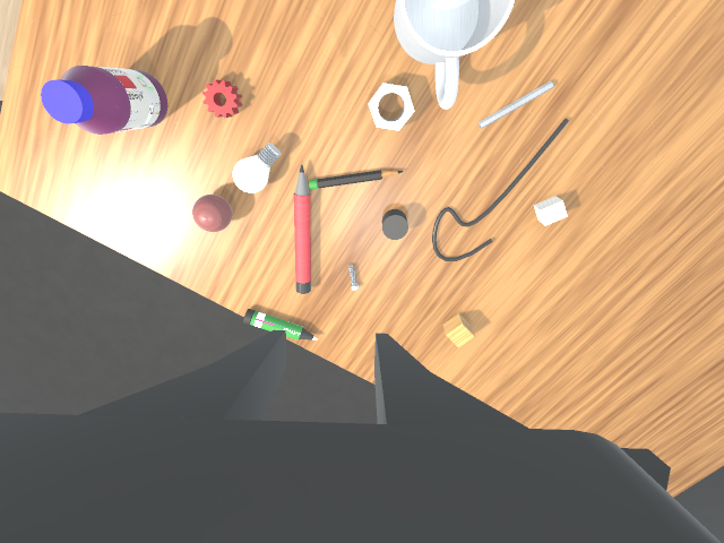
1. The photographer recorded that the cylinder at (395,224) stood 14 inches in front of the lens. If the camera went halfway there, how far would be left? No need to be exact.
7 inches
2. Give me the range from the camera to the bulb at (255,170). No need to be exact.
Around 13 inches
